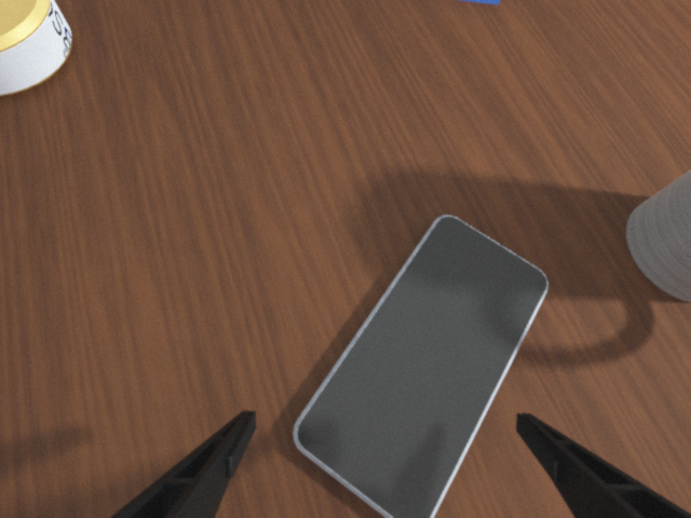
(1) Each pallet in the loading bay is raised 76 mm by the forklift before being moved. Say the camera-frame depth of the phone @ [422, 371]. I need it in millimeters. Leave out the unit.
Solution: 206
